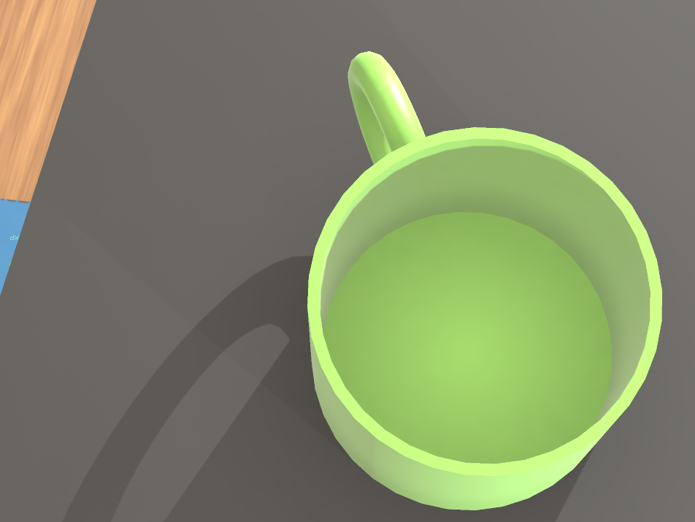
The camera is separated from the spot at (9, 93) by 133.9 centimeters.
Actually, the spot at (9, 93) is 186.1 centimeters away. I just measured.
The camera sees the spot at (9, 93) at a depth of 186.1 centimeters.
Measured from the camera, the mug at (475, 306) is 87.3 centimeters away.
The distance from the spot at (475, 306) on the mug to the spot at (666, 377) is 8.3 centimeters.
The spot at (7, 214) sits 174 centimeters from the camera.
